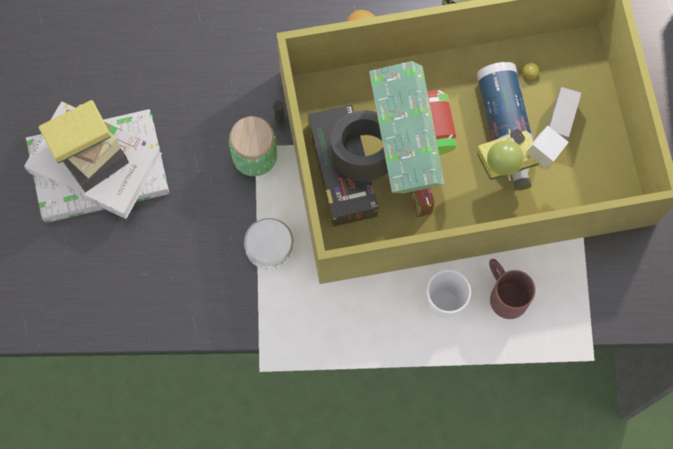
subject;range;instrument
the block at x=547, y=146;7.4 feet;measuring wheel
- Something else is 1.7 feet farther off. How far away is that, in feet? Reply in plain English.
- It works out to 9.1 feet.
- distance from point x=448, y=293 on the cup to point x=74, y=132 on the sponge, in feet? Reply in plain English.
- Straight line: 2.3 feet.
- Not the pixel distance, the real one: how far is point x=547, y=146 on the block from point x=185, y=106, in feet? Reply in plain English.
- Straight line: 2.1 feet.
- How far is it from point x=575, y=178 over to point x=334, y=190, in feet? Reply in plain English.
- 1.4 feet
